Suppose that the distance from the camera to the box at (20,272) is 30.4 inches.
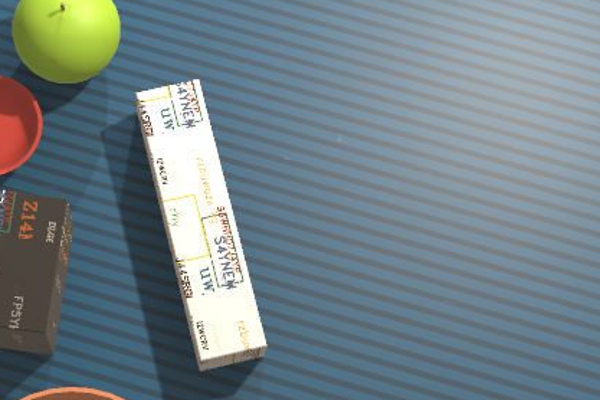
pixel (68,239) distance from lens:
32.2 inches
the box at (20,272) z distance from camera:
30.4 inches
